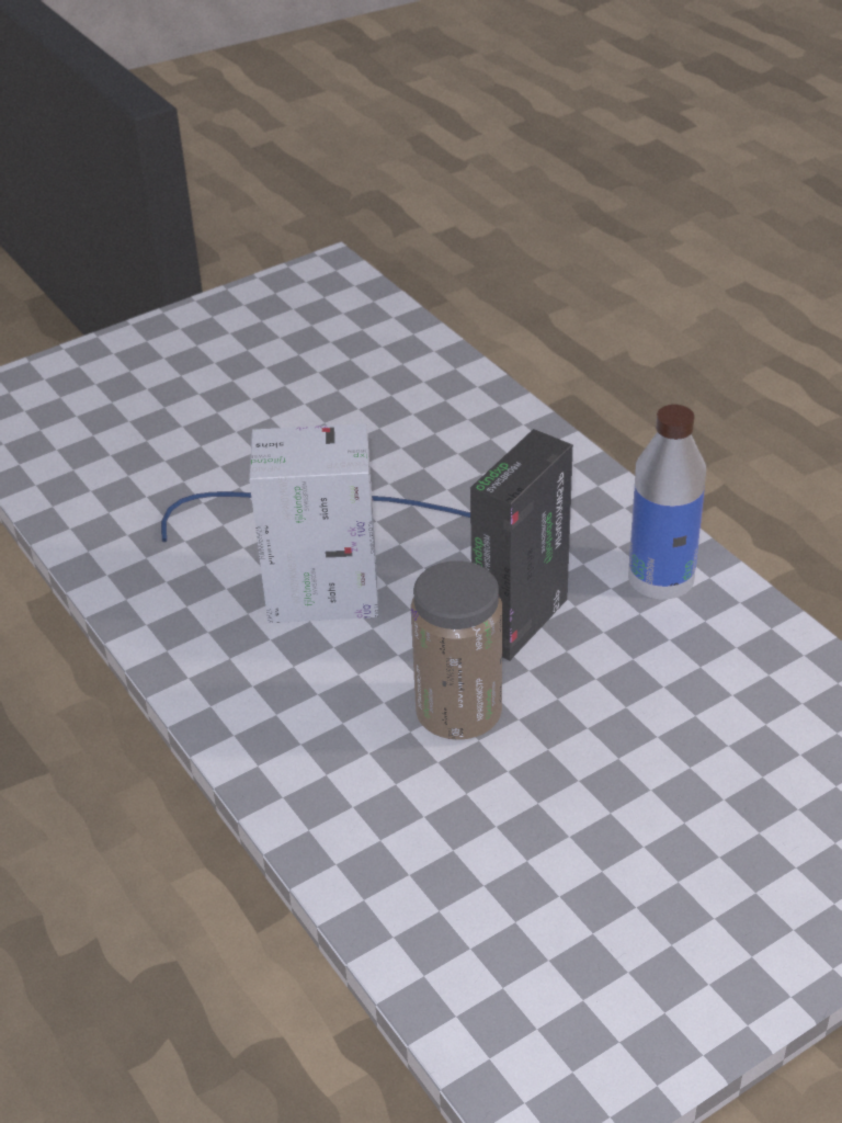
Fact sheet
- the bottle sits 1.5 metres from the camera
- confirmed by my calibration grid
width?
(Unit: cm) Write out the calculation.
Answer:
Distance ~ 150.0 cm (given)
Edge pixels: (634, 498), (702, 504)
Size in pixels = sqrt((702 - 634)**2 + (504 - 498)**2) = 68 px
Focal length ~ 1640 px
True size = distance * size in pixels / focal length = 150.0 * 68 / 1640 = 6.2 cm
